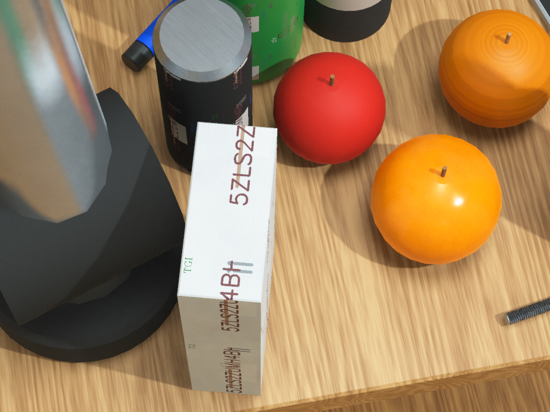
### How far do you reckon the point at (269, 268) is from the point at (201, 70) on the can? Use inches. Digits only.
4.5

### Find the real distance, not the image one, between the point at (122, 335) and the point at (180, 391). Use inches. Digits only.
2

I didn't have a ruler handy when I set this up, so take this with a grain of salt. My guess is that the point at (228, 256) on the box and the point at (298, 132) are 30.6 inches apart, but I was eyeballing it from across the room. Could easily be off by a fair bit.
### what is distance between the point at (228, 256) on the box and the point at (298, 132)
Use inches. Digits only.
7

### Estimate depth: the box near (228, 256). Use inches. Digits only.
27.2

